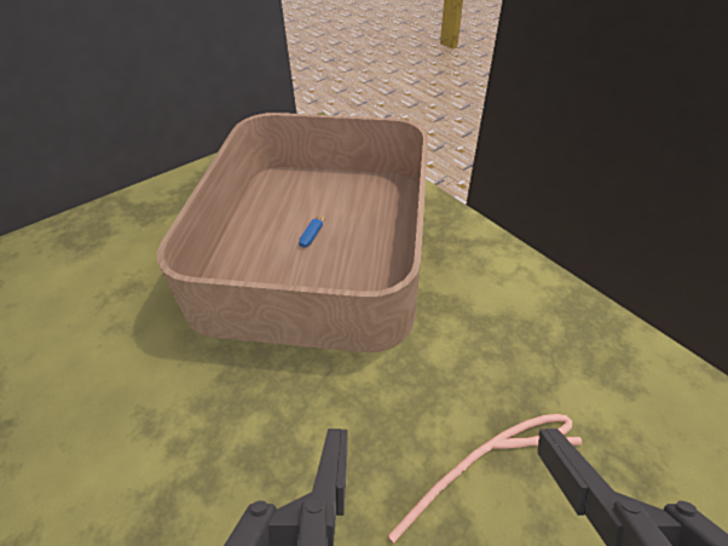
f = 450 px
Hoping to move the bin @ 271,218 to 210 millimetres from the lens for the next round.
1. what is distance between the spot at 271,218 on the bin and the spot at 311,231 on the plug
About 50 millimetres.
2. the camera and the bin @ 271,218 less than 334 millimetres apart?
No.
